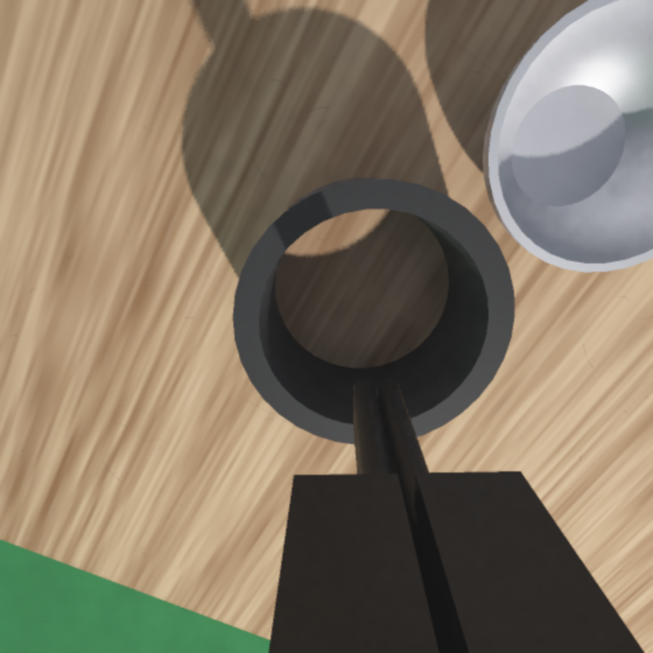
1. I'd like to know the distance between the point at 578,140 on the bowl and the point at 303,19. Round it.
I'd say 0.11 m.
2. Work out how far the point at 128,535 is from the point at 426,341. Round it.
My estimate is 0.19 m.
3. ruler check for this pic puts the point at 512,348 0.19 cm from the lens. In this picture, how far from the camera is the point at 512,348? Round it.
That 0.19 cm doesn't fit this picture. I'd estimate 0.19 m.
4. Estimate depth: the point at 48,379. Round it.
0.2 m or so.
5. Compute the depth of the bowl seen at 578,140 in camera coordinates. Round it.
Depth: 0.16 m.
